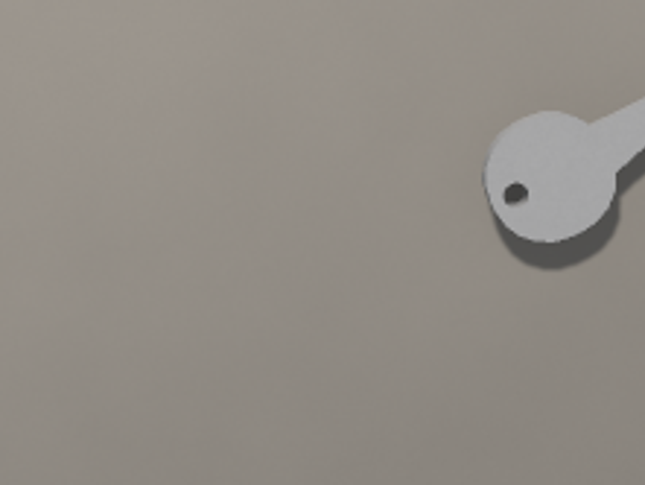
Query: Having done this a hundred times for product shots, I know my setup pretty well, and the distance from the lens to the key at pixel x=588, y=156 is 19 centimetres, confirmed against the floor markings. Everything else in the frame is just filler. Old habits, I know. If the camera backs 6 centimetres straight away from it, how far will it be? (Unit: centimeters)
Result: 25 centimetres
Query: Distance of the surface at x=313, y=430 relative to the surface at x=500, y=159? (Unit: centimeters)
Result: approx. 4.4 centimetres
